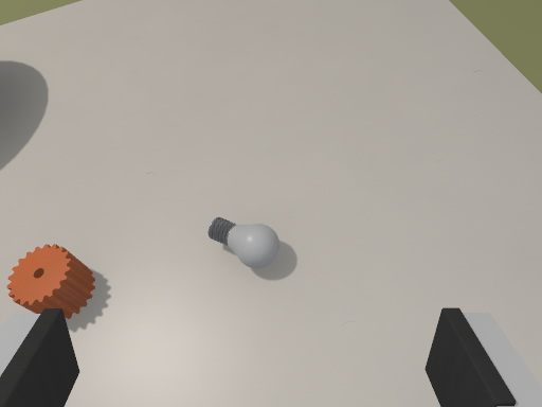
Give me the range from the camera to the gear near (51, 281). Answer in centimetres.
Relative to the camera, the gear near (51, 281) sits at a depth of 19.5 centimeters.
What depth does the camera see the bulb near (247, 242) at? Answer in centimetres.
Relative to the camera, the bulb near (247, 242) sits at a depth of 19.3 centimeters.
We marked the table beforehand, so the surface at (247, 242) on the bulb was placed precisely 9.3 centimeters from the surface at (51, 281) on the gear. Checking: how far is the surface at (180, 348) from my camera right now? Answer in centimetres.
The range from the camera to the surface at (180, 348) is 19.1 centimeters.
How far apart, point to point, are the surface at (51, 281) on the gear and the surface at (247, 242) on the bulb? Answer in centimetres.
Measured in 3D, the distance from the surface at (51, 281) on the gear to the surface at (247, 242) on the bulb is 9.3 centimeters.
